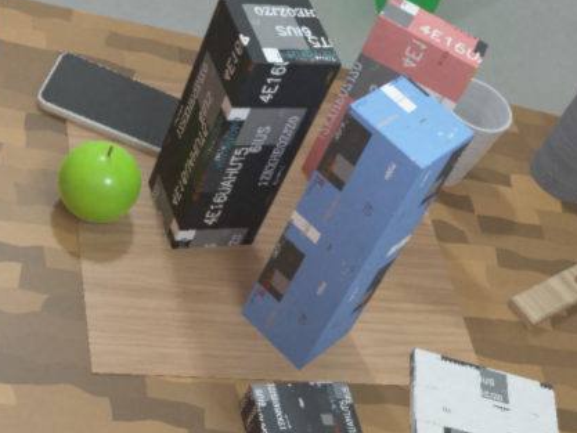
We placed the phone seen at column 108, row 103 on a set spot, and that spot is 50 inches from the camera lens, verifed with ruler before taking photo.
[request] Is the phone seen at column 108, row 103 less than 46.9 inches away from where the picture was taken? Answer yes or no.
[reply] no
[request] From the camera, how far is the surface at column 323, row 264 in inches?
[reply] 41.7
